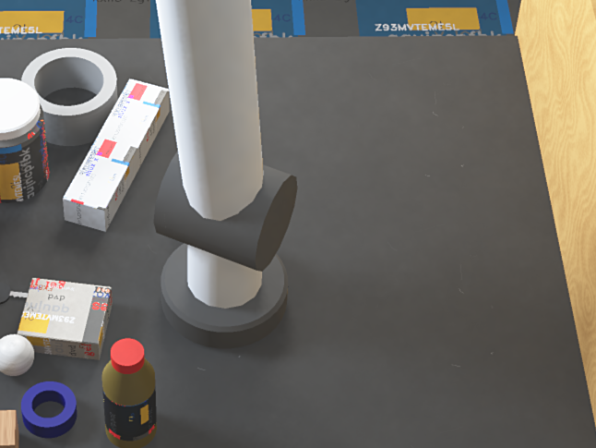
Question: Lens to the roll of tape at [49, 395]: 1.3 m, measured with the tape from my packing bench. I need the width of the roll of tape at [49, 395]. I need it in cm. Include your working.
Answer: Depth = 130.0 cm (given)
Edge pixels: (21, 410), (76, 410)
Size in pixels = 76 - 21 = 55 px
Focal length: about 1710 px
Physical size = depth * size in pixels / focal length = 130.0 * 55 / 1710 = 4.2 cm
